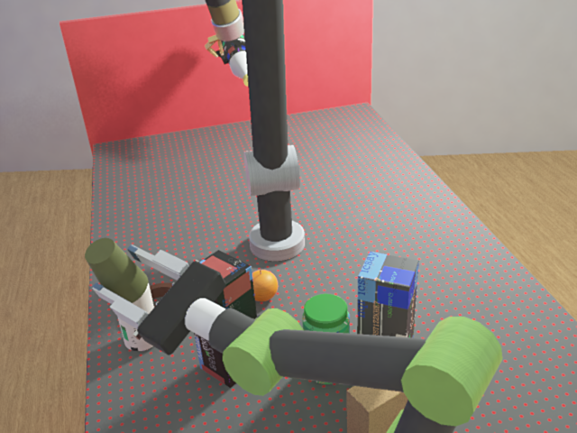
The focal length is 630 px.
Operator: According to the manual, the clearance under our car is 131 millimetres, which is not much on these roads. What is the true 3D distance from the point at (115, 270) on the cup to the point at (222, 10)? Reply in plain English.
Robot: Straight line: 794 millimetres.
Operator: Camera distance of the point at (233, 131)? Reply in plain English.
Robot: 1841 millimetres or so.
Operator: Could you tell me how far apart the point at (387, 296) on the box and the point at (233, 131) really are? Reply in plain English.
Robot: Just about 1037 millimetres.
